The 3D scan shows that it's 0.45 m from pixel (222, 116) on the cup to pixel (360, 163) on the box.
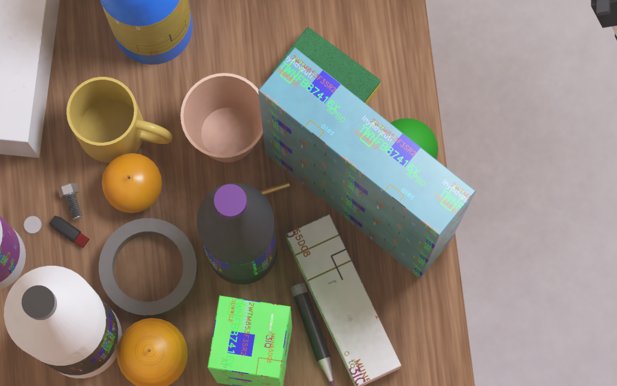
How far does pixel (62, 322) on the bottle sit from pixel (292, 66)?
0.42 m
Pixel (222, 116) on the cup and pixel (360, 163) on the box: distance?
0.45 m
